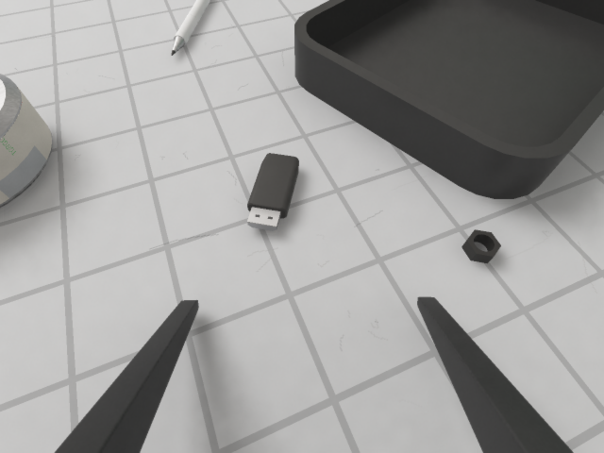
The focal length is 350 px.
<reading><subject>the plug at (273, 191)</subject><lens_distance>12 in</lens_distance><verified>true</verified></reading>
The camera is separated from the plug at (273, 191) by 12 in.
